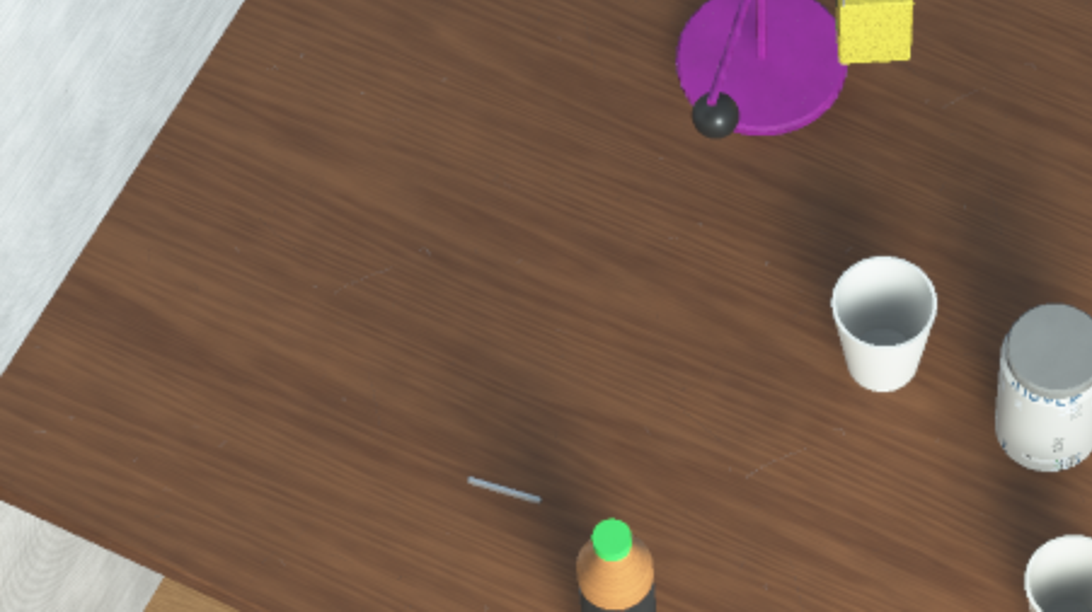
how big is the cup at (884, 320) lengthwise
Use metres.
About 0.11 metres
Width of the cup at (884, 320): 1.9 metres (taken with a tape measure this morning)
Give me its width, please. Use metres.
That 1.9 metres doesn't fit this picture. I'd estimate 0.08 metres.
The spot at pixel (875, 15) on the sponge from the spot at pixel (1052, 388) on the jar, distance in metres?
About 0.37 metres
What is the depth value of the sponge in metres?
About 3.35 metres
